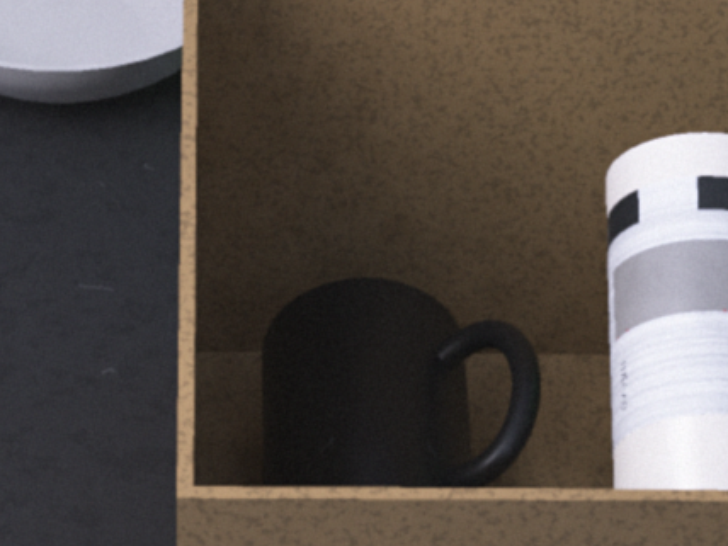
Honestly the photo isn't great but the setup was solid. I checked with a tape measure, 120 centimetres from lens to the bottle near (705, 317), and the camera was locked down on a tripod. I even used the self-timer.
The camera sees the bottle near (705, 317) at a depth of 120 centimetres.
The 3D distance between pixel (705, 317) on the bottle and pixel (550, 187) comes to 21.1 centimetres.
